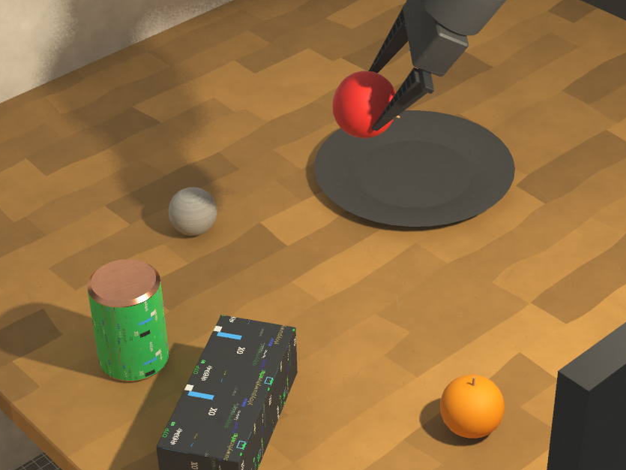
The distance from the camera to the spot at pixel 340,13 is 2.08 metres.
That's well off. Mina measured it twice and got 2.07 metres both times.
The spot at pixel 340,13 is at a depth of 2.07 metres.
